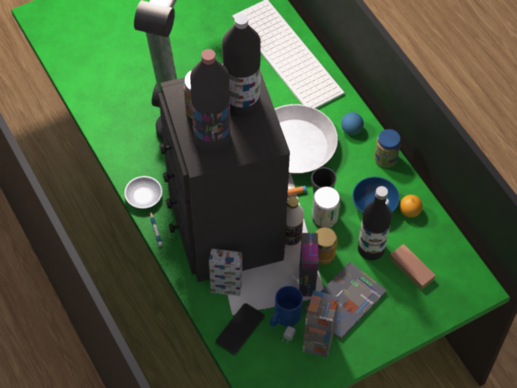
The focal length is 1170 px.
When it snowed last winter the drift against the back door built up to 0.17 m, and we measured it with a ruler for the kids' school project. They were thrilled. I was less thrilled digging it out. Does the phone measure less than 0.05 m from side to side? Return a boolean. false
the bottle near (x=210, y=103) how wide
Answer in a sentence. In reality, the bottle near (x=210, y=103) is 0.09 m wide.
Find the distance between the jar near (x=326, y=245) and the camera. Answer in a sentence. Along the camera's viewing axis, the jar near (x=326, y=245) is 3.13 m out.
